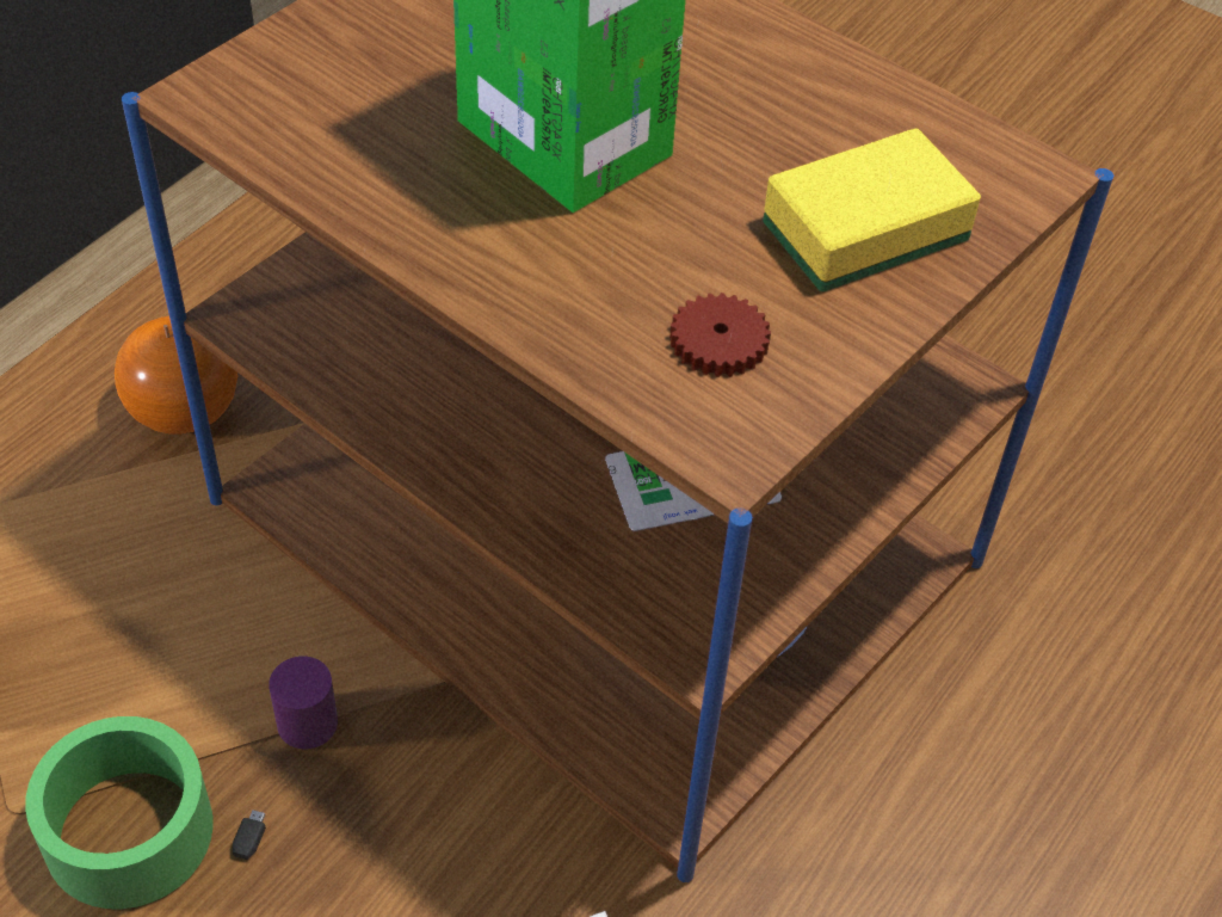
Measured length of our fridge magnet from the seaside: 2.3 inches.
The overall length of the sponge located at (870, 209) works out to 3.6 inches.
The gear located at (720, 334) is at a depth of 31.8 inches.
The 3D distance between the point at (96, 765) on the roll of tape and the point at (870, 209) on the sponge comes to 21.3 inches.
